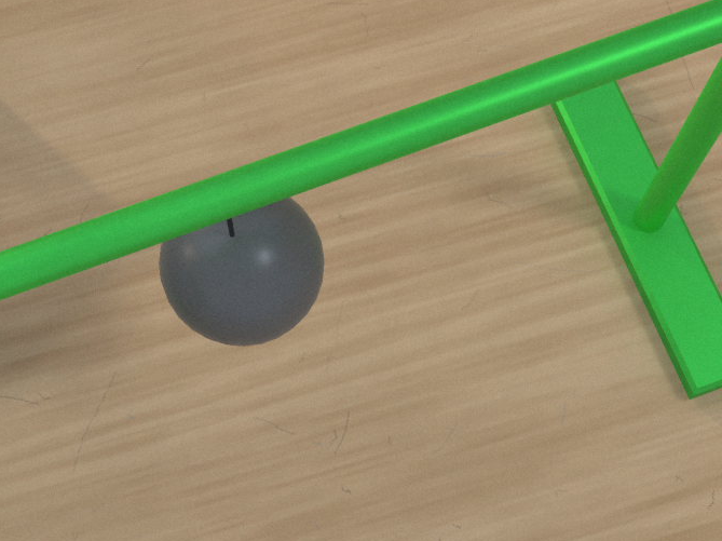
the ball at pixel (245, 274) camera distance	459 mm.
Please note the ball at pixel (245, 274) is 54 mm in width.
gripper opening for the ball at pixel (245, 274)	54 mm.
